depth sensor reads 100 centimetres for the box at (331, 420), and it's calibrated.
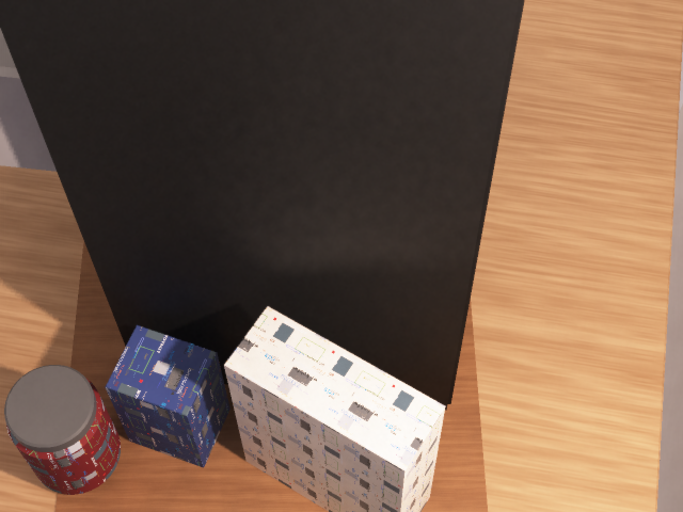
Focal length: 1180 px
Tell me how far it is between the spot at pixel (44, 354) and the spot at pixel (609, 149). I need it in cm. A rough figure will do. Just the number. 71
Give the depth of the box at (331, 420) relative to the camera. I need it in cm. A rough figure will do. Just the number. 100
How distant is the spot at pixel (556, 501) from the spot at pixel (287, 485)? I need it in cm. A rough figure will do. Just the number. 28
